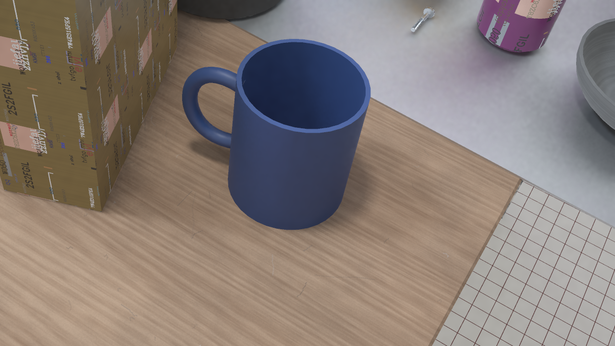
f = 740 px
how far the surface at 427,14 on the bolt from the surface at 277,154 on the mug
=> around 26.9 centimeters
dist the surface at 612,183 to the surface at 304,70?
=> around 24.5 centimeters
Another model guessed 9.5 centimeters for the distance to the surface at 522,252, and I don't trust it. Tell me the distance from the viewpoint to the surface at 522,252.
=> around 158.2 centimeters
